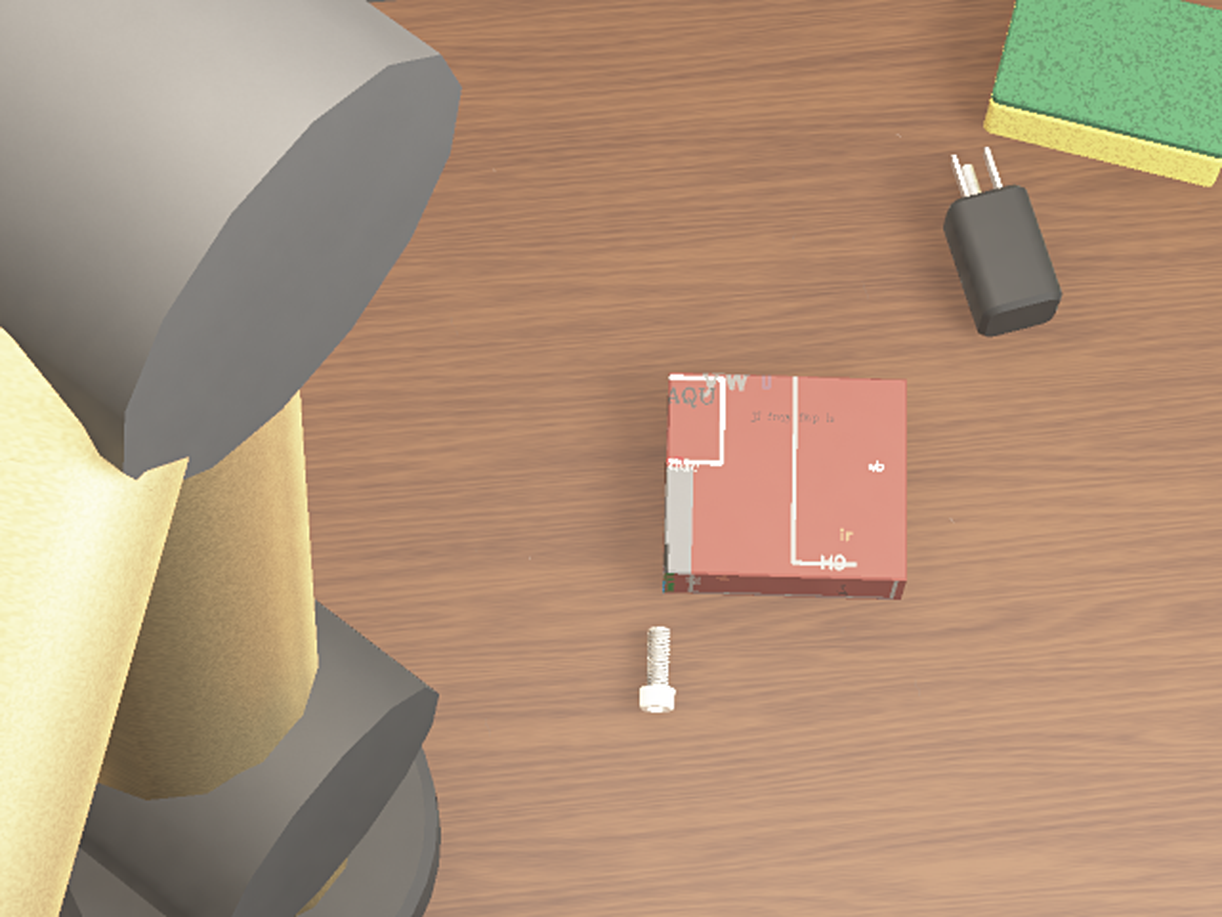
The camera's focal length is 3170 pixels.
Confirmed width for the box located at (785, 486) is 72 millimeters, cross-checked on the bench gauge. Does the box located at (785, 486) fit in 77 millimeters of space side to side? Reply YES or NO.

YES

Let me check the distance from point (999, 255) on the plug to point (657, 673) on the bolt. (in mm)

About 166 millimeters

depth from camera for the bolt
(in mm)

About 944 millimeters

